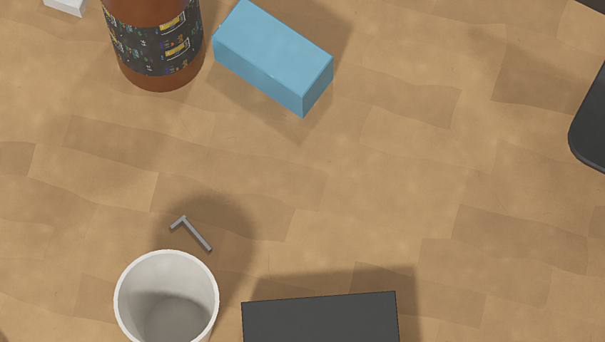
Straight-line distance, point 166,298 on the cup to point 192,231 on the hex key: 0.06 metres.
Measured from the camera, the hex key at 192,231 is 1.62 metres away.
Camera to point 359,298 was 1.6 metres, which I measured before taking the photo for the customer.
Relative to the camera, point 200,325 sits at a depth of 1.64 metres.
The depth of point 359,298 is 1.6 metres.
